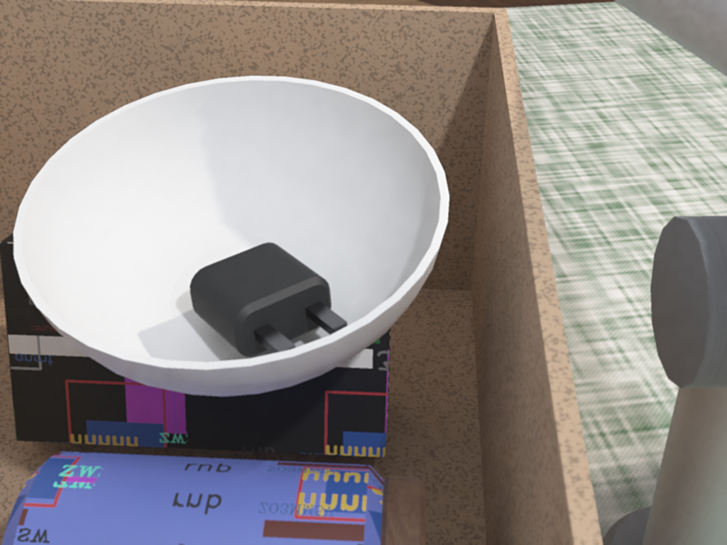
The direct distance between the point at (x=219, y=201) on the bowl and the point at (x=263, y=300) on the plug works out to 9cm.
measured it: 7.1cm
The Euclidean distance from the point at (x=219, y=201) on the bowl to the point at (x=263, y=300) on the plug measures 7.1cm.
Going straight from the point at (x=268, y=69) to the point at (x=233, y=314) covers 16.1cm.
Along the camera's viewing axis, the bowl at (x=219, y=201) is 35.3cm out.
